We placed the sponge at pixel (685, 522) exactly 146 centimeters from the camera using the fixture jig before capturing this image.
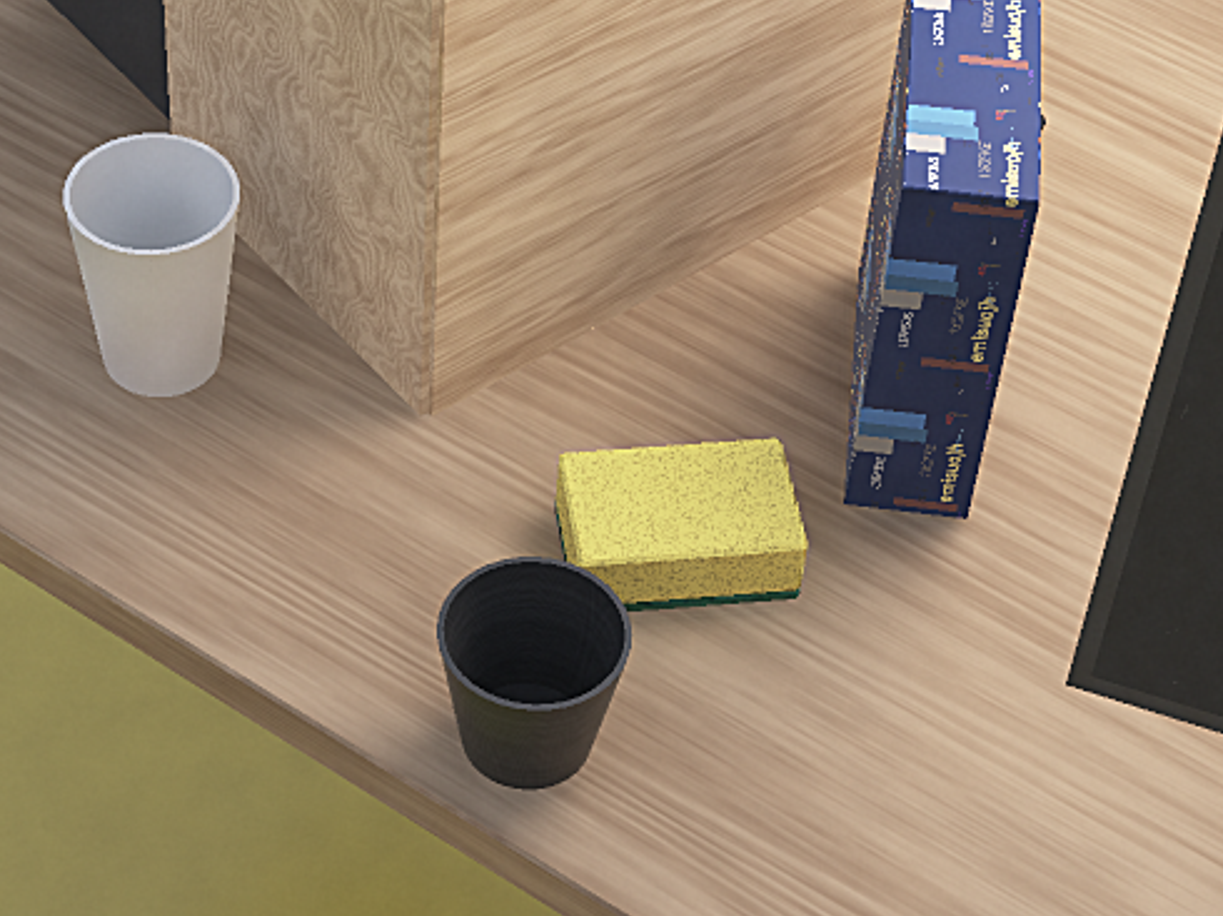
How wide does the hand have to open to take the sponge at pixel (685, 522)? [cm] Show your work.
Depth ~ 146.0 cm, as given
Endpoints: (675, 445), (687, 604)
Apparent size = sqrt((687 - 675)**2 + (604 - 445)**2) = 159 px
Focal length ~ 3060 px
Real size = depth * apparent size / focal length = 146.0 * 159 / 3060 = 7.6 cm
